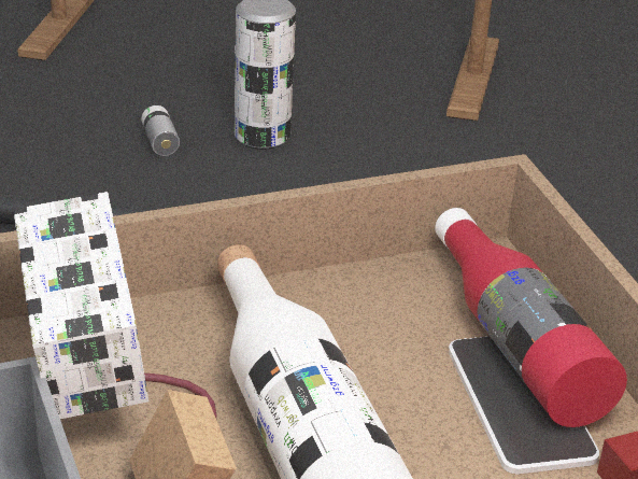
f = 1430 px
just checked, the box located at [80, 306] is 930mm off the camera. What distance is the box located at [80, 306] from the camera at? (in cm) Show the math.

Depth = 93.0 cm (from the question)
So the depth is 93.0 cm.
